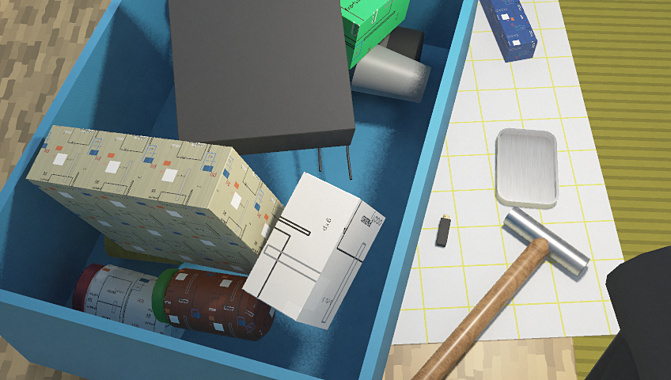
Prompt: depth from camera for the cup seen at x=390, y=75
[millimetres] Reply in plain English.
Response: Estimated at 980 mm.

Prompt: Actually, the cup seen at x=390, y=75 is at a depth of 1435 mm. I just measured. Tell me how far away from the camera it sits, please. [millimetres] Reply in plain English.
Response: It's 1435 mm away.

